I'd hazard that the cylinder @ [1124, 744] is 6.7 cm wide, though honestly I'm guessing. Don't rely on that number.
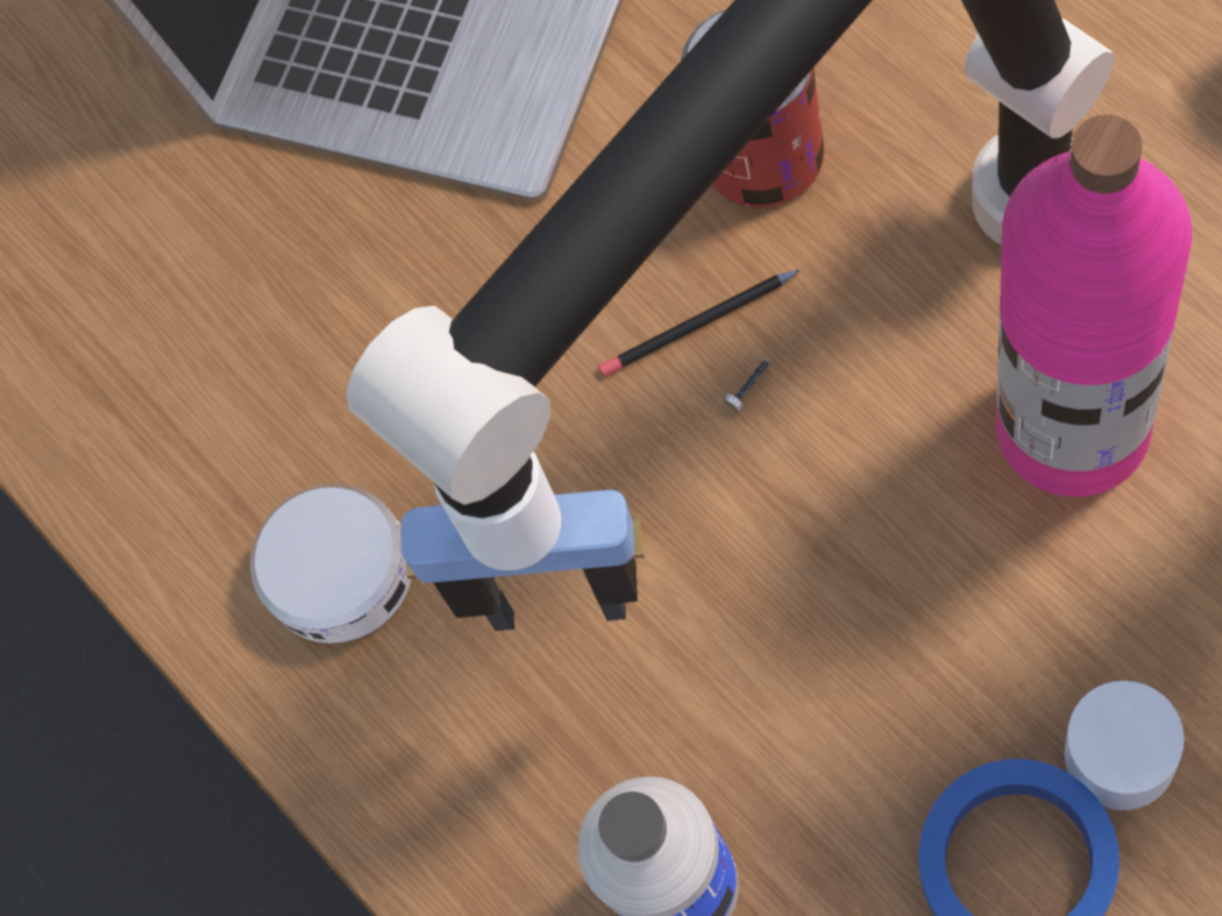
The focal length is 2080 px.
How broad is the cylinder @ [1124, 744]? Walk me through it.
Distance ≈ 106.9 cm
Edge pixels: (1081, 700), (1169, 785)
Apparent span = √((1169 - 1081)² + (785 - 700)²) = 122 px
Physical span = distance × apparent span / focal length = 106.9 × 122 / 2080 = 6.3 cm
